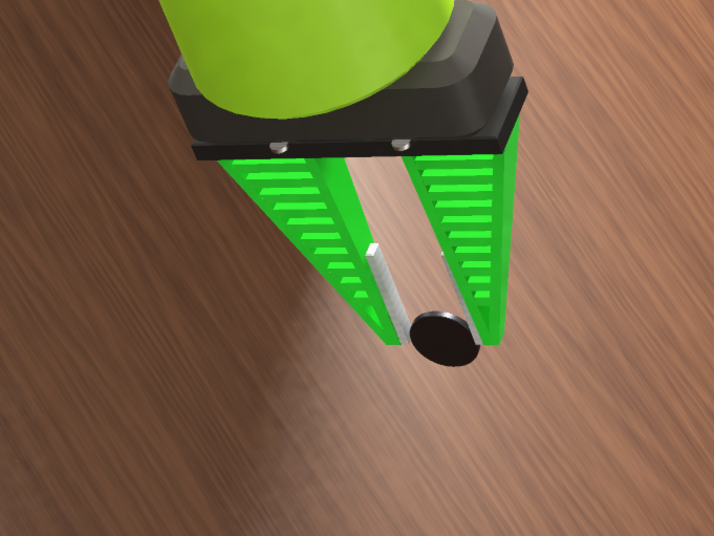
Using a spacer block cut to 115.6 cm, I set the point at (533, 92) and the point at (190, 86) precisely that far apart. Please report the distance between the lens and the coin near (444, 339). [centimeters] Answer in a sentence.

The camera is 92.2 cm from the coin near (444, 339).

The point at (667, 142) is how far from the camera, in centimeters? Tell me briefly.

Depth: 201.4 cm.

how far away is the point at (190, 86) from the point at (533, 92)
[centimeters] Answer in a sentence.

I get 115.6 cm.

